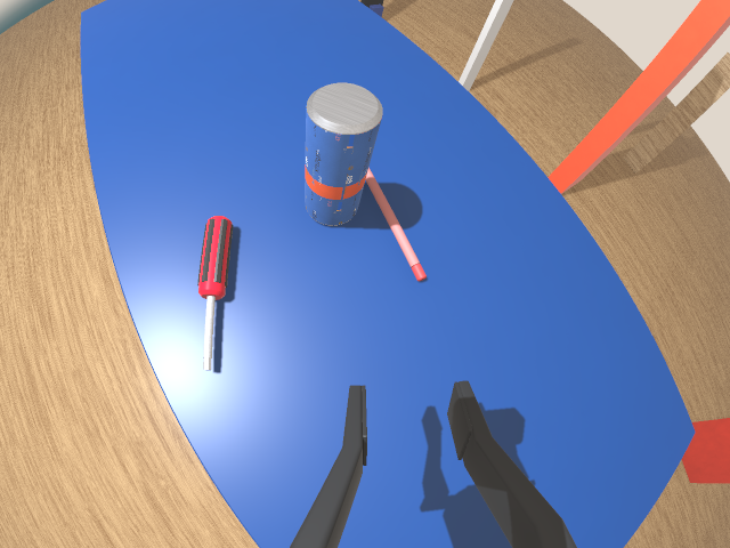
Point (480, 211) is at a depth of 14.5 in.
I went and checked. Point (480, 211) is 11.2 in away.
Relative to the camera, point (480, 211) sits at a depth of 11.2 in.
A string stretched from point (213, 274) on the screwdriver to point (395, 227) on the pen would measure 5.2 in.
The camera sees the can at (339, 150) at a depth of 6.9 in.
